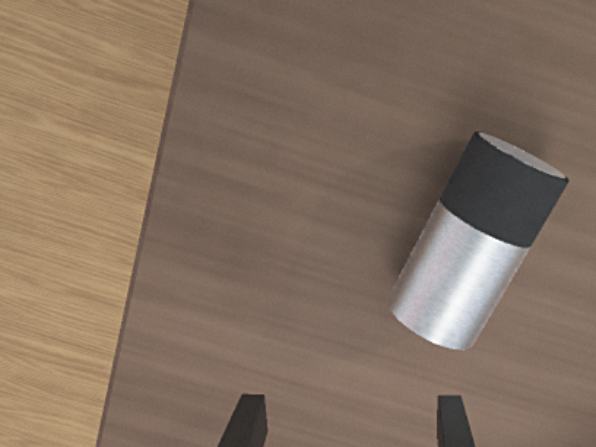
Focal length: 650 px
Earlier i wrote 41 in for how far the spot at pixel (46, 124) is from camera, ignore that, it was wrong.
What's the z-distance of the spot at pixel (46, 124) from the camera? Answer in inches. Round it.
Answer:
35 in
